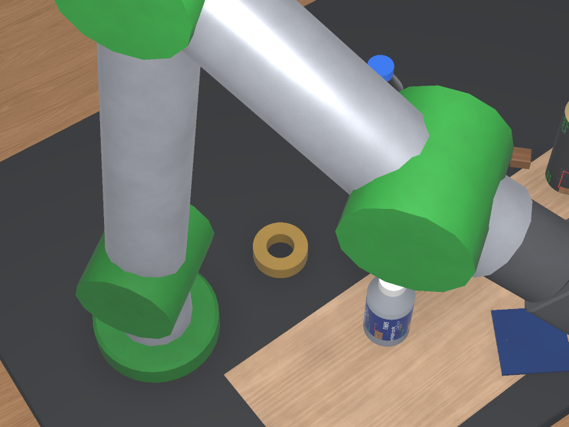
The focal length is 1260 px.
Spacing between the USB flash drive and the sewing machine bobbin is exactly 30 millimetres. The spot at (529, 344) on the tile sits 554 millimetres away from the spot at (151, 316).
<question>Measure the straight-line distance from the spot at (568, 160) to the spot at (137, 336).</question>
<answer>About 685 millimetres</answer>
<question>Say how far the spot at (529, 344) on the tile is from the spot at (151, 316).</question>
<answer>554 millimetres</answer>
